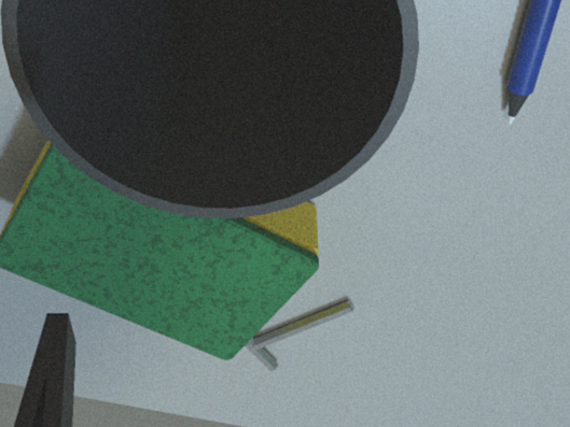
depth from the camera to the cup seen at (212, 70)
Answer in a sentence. The z-distance from the camera to the cup seen at (212, 70) is 20.8 cm.
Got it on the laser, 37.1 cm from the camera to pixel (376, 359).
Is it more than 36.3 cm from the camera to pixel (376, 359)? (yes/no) Yes.
